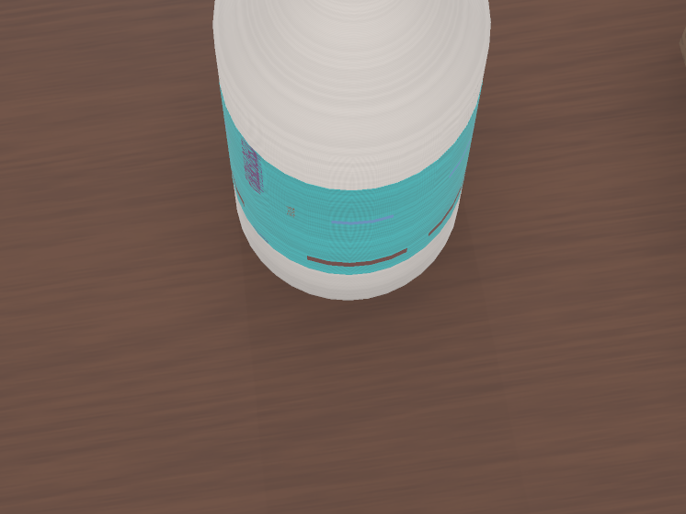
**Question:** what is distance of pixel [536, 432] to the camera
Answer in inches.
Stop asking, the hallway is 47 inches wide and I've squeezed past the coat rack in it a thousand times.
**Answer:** Roughly 35.9 inches.

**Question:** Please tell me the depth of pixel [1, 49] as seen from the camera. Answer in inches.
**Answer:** Roughly 37.1 inches.

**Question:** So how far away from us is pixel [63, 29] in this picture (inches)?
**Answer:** Roughly 37.1 inches.

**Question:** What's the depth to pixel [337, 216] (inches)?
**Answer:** Roughly 31.8 inches.

